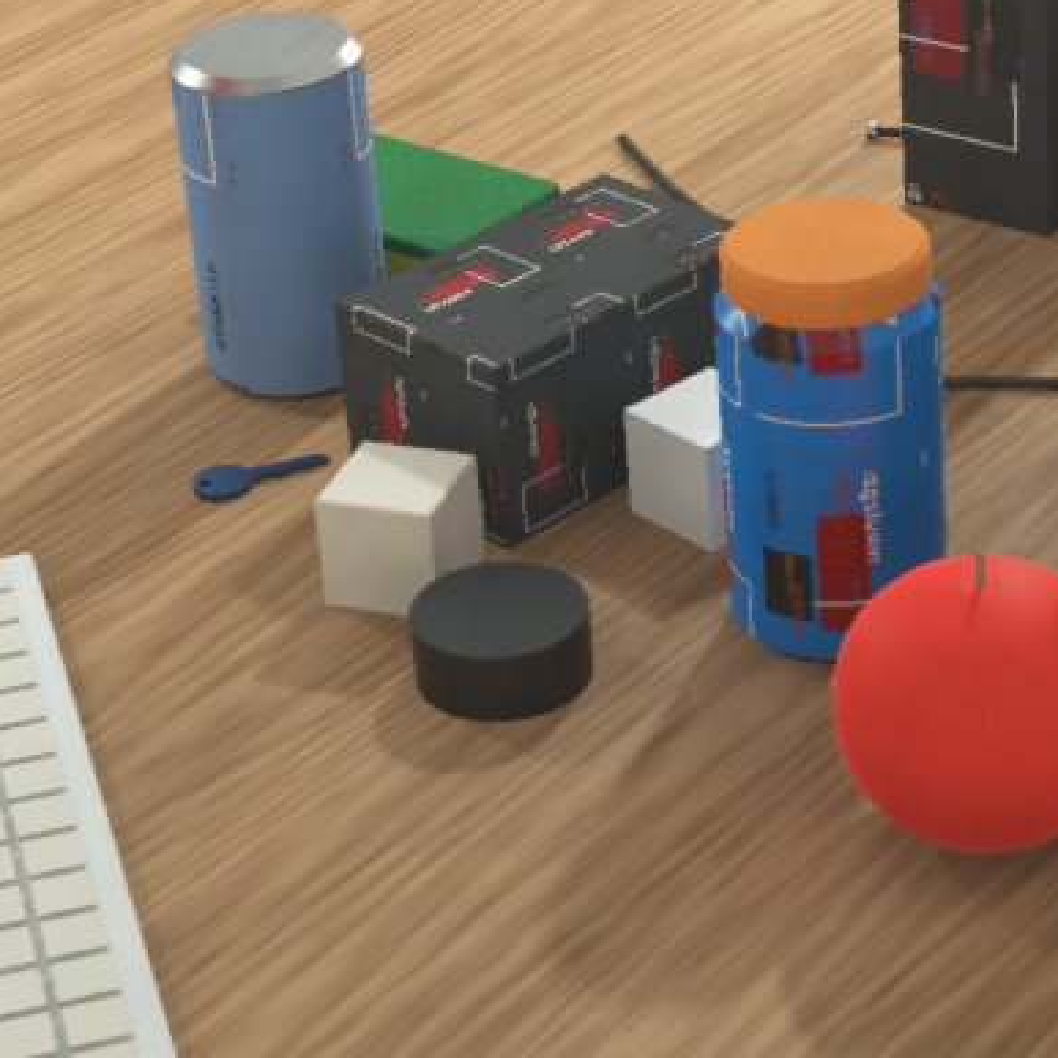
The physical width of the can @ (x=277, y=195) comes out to 6.3 cm.
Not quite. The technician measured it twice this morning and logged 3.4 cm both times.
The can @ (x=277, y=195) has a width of 3.4 cm.
